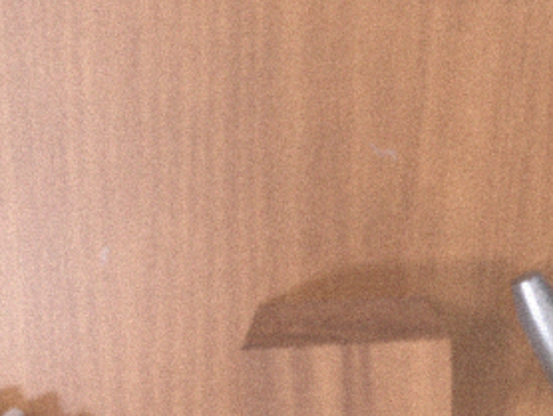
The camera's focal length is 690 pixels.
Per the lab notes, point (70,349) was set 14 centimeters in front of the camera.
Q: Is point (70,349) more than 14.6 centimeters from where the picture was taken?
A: no
